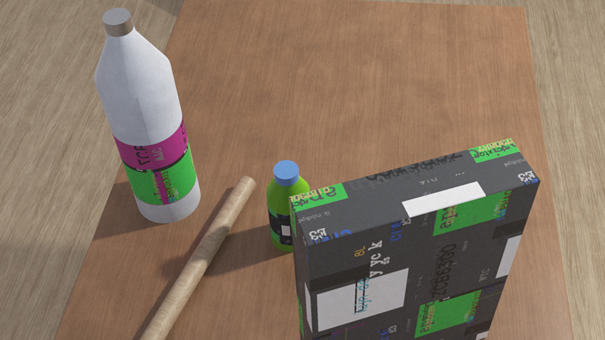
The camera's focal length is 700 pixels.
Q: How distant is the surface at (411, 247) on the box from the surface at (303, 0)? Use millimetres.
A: 759 mm.
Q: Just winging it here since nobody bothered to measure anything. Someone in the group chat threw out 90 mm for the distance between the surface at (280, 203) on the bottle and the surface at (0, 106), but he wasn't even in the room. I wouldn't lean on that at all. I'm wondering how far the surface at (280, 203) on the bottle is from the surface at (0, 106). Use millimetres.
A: 1993 mm.
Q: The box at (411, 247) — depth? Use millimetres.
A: 619 mm.
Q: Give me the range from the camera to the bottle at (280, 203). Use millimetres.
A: 838 mm.
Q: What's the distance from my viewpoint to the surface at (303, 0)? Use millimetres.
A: 1269 mm.
